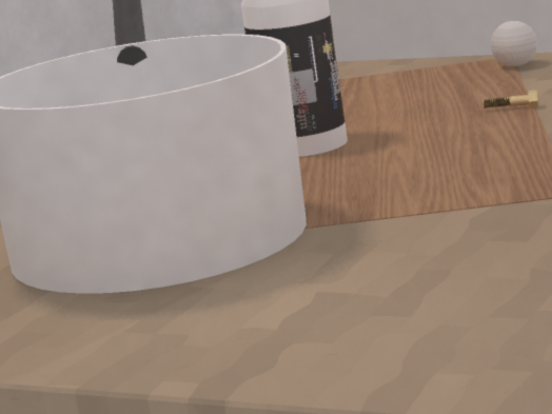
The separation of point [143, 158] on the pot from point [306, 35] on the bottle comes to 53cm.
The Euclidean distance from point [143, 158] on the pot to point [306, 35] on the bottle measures 53cm.
